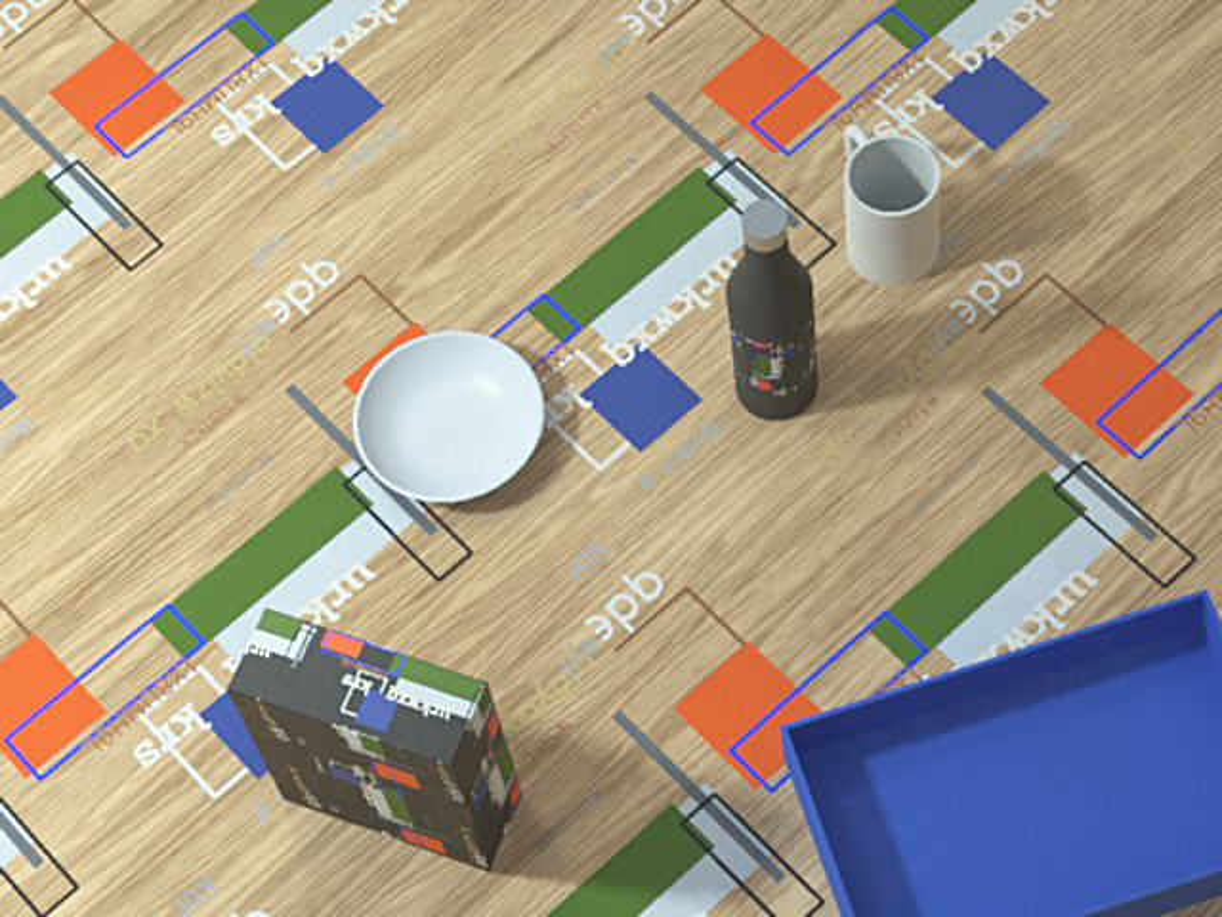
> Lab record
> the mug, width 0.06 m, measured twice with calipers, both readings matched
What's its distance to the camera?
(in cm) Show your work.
Real size = 6.0 cm (given)
Opposite edges: (846, 205), (938, 205)
Size in pixels = 938 - 846 = 92 px
Focal length: about 3060 px
Distance = focal length * real size / size in pixels = 3060 * 6.0 / 92 = 199.6 cm
